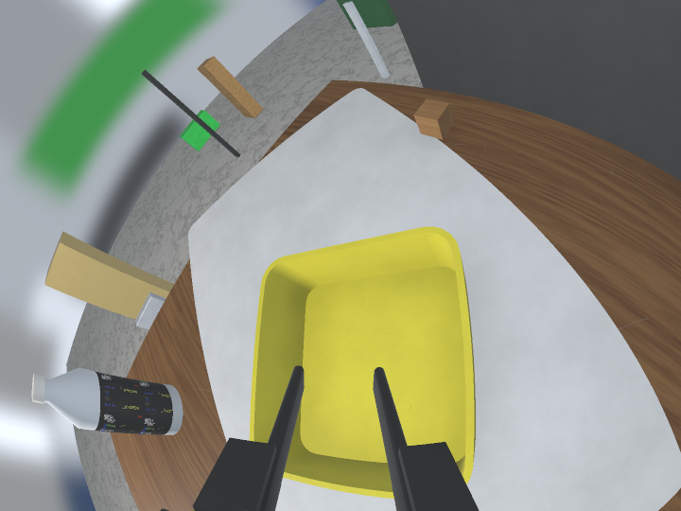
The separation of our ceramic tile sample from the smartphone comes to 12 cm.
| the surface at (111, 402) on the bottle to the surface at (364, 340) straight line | 27.1 cm |
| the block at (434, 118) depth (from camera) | 23.8 cm |
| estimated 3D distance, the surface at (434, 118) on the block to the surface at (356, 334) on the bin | 20.6 cm |
